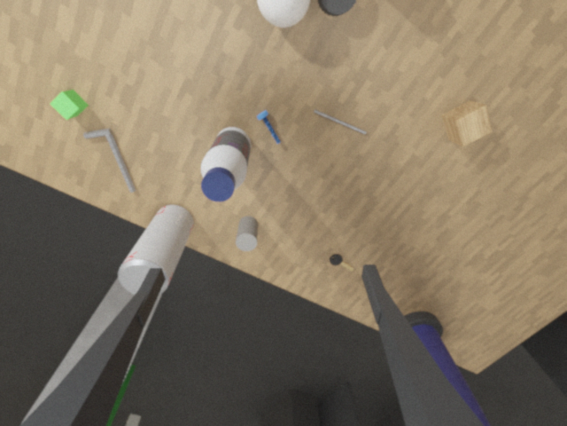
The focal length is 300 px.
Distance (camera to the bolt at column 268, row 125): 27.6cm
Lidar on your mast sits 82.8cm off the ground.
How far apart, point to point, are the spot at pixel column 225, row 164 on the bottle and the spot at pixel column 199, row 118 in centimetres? 9.3cm
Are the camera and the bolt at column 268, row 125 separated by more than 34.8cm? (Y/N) N
